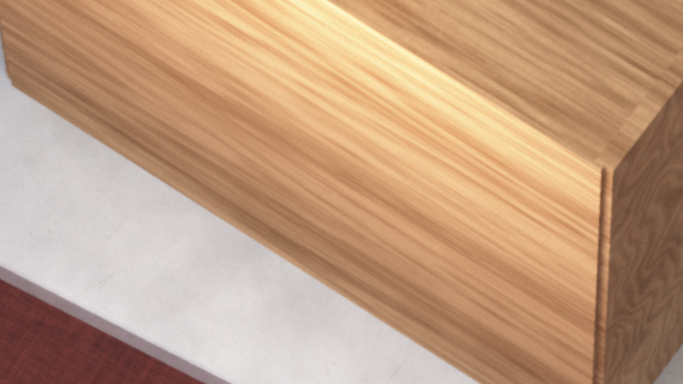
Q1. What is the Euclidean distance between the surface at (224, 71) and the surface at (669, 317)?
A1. 36 centimeters.

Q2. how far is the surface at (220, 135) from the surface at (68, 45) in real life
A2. 13 centimeters.

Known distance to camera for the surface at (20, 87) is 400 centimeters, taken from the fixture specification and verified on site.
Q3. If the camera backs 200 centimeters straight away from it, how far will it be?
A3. 600 centimeters.

